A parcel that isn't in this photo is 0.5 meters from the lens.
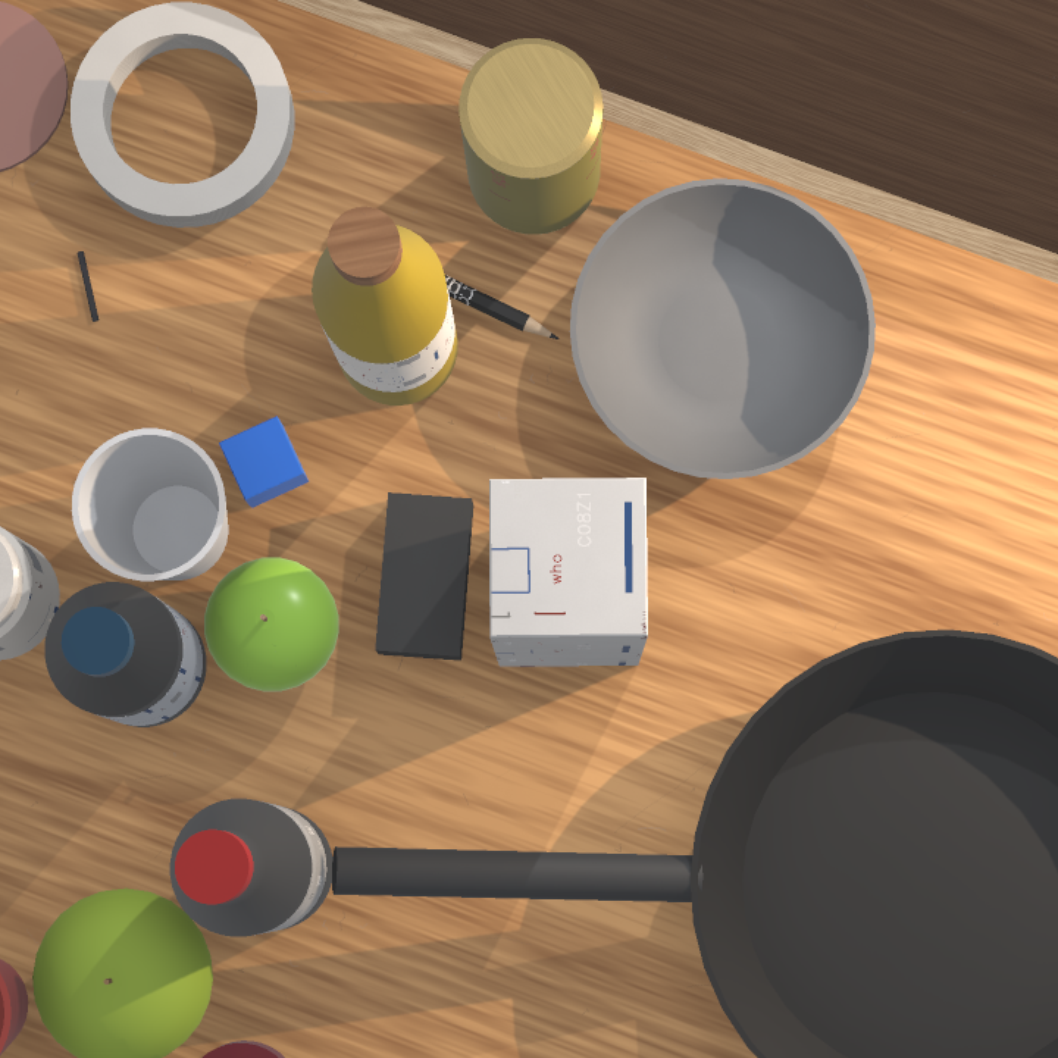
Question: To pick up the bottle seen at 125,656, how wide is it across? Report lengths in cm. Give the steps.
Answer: Depth: about 126.7 cm
Opposite edges: (92, 712), (159, 600)
Size in pixels = sqrt((159 - 92)^2 + (712 - 600)^2) = 131 px
Focal length: about 2810 px
True size = depth * size in pixels / focal length = 126.7 * 131 / 2810 = 5.9 cm
